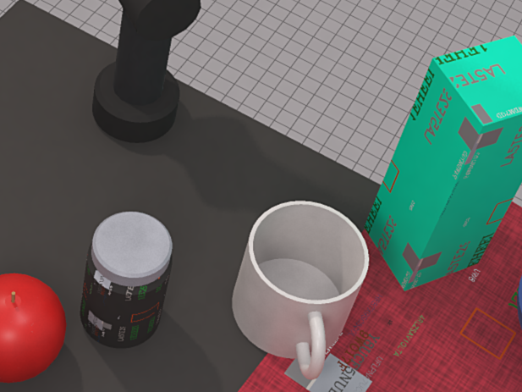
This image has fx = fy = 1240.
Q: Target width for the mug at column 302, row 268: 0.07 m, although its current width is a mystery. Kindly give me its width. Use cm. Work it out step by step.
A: Depth: about 90.3 cm
Edge pixels: (243, 260), (351, 307)
Span in pixels = sqrt((351 - 243)^2 + (307 - 260)^2) = 118 px
True span = depth * span in pixels / focal length = 90.3 * 118 / 1240 = 8.6 cm
